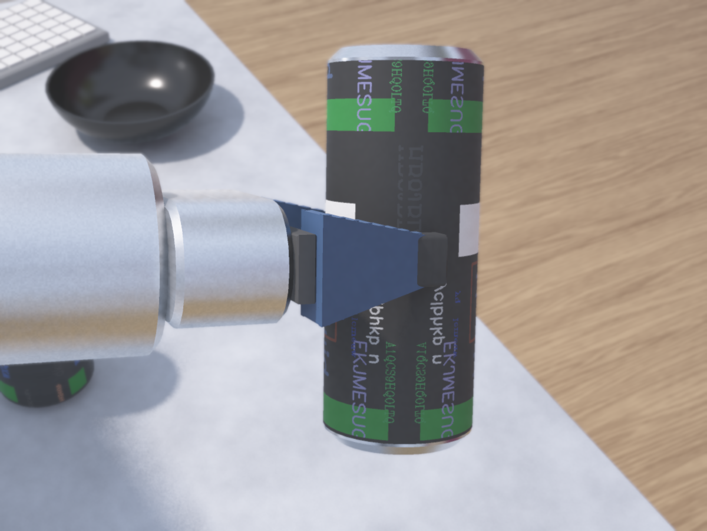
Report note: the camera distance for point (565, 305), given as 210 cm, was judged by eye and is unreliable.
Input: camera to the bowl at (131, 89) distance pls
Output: The bowl at (131, 89) sits 100.3 cm from the camera.
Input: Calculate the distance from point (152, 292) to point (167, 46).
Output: Point (152, 292) and point (167, 46) are 76 cm apart.
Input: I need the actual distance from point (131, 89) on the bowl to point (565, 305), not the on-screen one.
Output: A string stretched from point (131, 89) on the bowl to point (565, 305) would measure 120.2 cm.
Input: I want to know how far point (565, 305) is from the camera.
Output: The distance from the camera to point (565, 305) is 198.2 cm.
